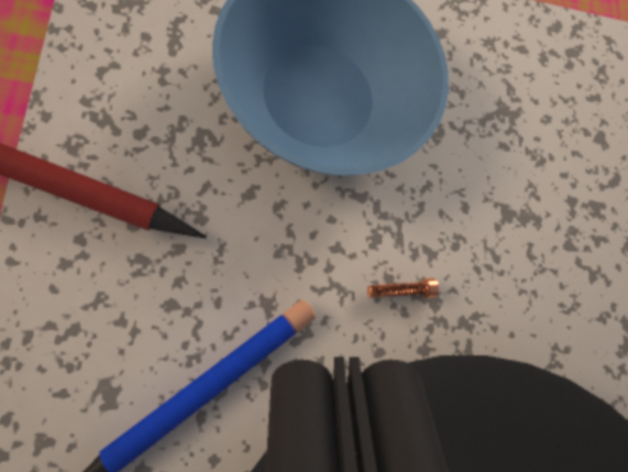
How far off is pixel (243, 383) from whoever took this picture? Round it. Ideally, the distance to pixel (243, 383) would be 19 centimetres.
Approx. 20 centimetres.
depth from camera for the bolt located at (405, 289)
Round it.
Approx. 22 centimetres.
